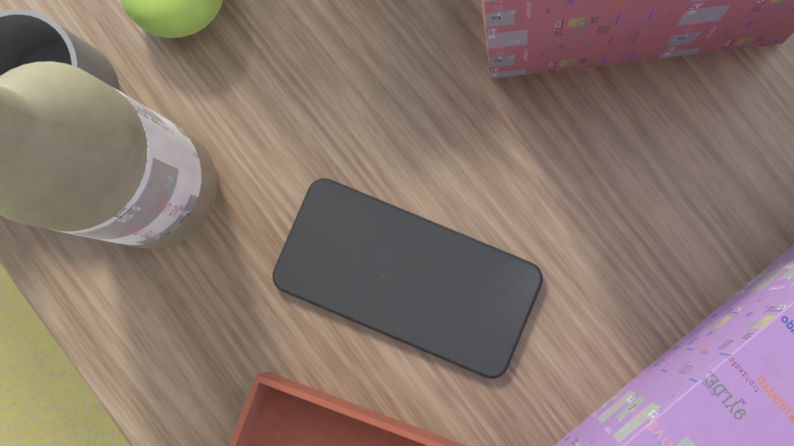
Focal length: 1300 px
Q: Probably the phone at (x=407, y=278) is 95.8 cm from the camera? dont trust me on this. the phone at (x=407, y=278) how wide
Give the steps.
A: Distance from the camera ≈ 75.7 cm
Endpoints: (384, 333), (431, 221)
Apparent size = √((431 − 384)² + (333 − 221)²) = 121 px
Real size = distance from the camera × apparent size ÷ focal length = 75.7 × 121 ÷ 1300 = 7.0 cm
